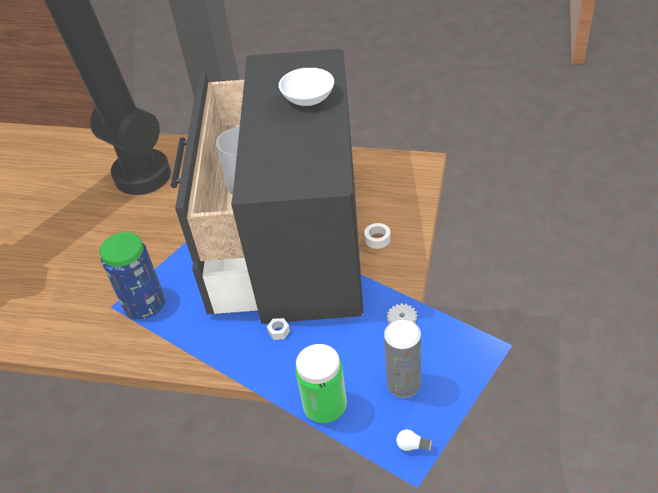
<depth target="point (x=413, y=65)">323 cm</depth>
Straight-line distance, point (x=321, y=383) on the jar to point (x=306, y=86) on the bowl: 51 cm.
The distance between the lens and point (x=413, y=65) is 323 cm.
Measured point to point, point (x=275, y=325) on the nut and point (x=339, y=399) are 22 cm apart.
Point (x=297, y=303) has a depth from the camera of 123 cm.
